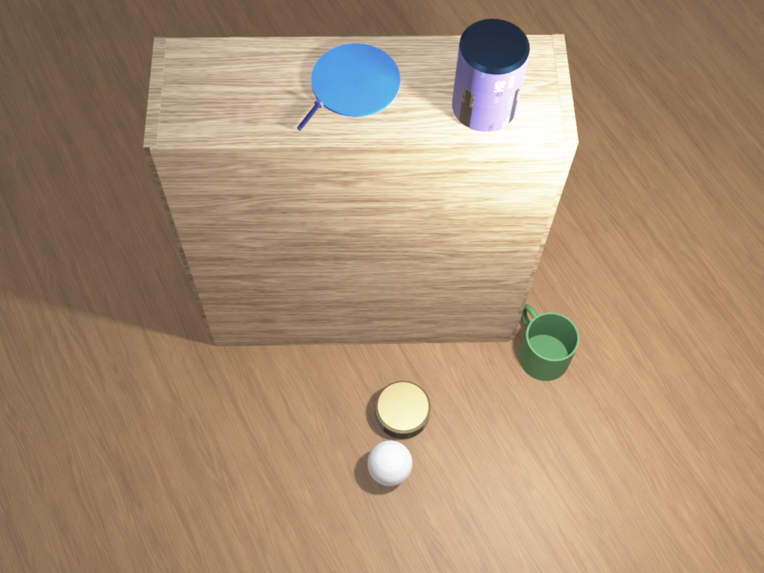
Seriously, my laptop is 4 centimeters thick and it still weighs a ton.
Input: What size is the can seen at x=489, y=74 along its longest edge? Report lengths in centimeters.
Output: 13 centimeters
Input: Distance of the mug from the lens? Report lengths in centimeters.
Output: 162 centimeters
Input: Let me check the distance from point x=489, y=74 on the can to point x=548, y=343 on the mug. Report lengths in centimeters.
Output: 68 centimeters
